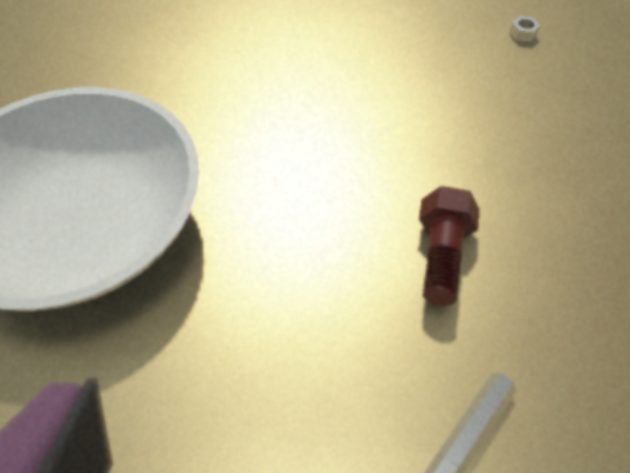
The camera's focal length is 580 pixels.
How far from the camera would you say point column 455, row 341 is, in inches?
approx. 6.4 inches

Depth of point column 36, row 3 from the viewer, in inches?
approx. 9.7 inches

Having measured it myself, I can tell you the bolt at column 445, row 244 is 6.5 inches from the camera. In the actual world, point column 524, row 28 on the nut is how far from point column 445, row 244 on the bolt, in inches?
approx. 4.6 inches

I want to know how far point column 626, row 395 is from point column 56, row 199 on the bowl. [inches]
approx. 6.9 inches

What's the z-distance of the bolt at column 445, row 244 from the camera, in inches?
6.5 inches

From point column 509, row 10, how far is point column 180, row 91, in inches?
approx. 5.6 inches

